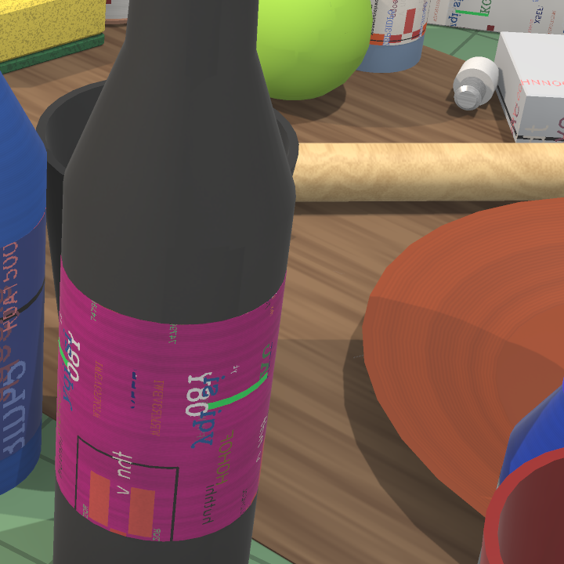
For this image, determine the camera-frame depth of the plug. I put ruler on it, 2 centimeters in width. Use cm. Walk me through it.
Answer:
Actual size ≈ 2.0 cm (given)
Opposite edges: (457, 74), (492, 92)
Apparent size = sqrt((492 - 457)^2 + (92 - 74)^2) = 39 px
Focal length ≈ 1530 px
Depth = focal length * actual size / apparent size = 1530 * 2.0 / 39 = 78.5 cm
